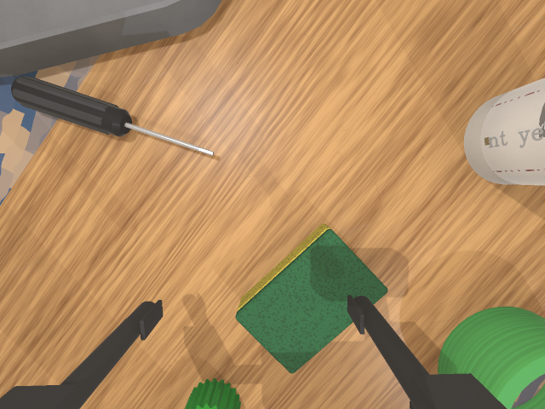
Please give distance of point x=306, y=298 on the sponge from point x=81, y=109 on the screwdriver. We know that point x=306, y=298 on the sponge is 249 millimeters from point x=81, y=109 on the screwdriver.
249 millimeters
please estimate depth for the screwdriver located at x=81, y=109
212 millimeters
